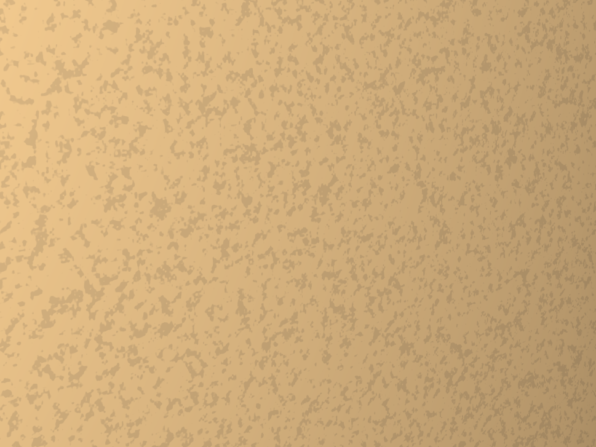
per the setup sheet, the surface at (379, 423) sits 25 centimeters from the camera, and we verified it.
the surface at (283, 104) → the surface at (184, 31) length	2.6 centimeters
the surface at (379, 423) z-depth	25 centimeters
